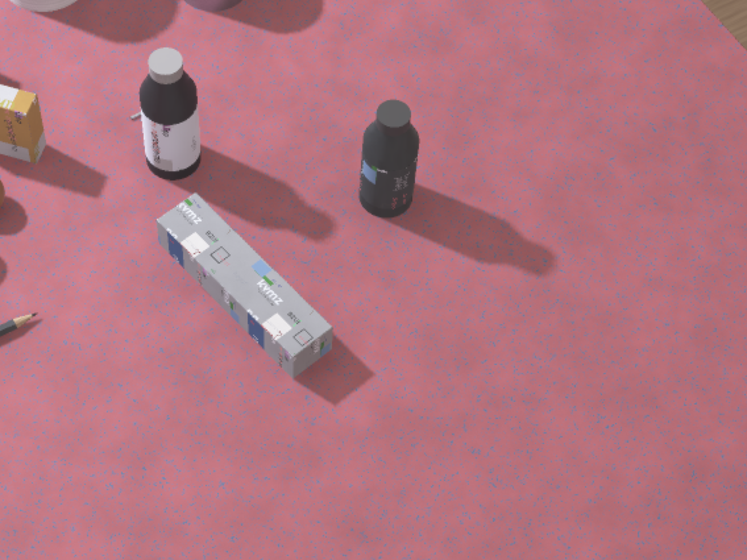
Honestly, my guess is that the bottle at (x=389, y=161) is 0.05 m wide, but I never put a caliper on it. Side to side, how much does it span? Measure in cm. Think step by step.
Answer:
Depth: about 155.6 cm
Edges: (361, 156), (416, 161)
Span in pixels = sqrt((416 - 361)^2 + (161 - 156)^2) = 55 px
Focal length: about 1760 px
Actual span = depth * span in pixels / focal length = 155.6 * 55 / 1760 = 4.9 cm
